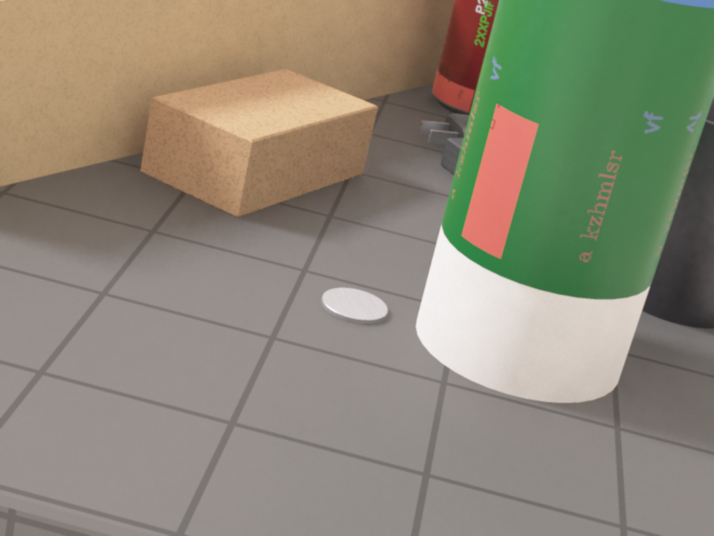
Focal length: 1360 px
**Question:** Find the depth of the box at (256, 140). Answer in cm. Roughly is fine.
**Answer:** That's 54 cm.

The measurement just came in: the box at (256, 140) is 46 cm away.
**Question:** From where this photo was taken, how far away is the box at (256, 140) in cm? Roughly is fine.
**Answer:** 46 cm from the camera.

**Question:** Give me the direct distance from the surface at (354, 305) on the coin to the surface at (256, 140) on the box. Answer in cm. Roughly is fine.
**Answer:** Straight line: 7 cm.

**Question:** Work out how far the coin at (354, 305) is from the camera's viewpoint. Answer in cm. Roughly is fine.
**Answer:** Depth: 42 cm.

